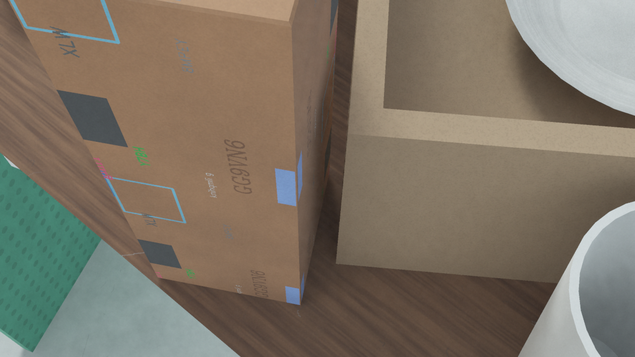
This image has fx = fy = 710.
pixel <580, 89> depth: 36 centimeters
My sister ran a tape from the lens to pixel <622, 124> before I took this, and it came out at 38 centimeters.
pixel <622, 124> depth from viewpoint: 38 centimeters
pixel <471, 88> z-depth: 39 centimeters
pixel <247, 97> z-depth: 18.6 centimeters
